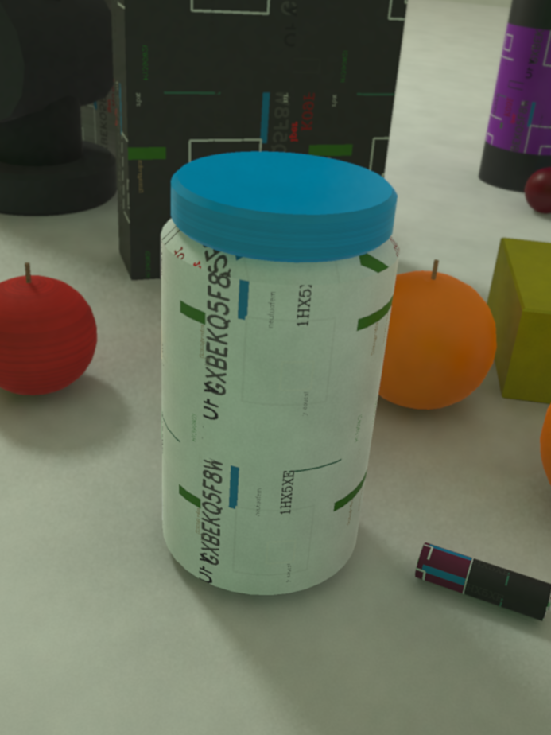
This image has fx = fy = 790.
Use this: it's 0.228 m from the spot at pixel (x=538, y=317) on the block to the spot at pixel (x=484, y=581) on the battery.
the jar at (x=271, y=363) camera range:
0.331 m
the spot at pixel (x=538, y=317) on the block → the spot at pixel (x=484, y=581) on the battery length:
0.228 m
